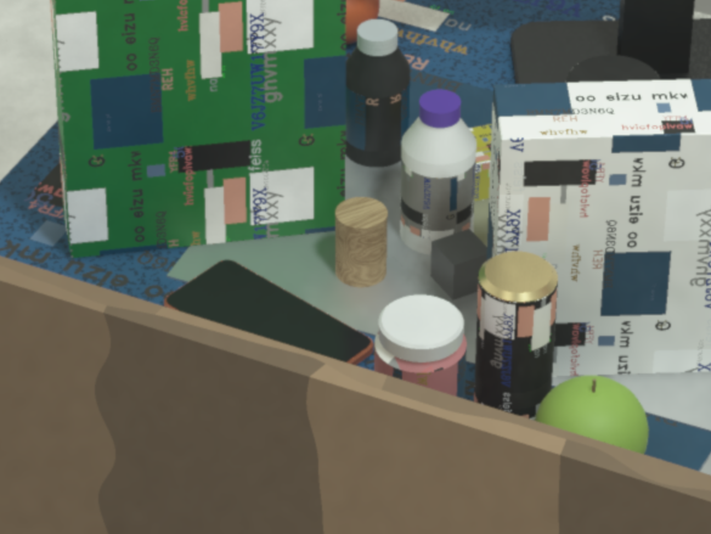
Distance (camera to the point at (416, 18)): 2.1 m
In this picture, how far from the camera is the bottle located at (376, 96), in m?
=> 1.9 m
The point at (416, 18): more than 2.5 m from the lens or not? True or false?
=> false
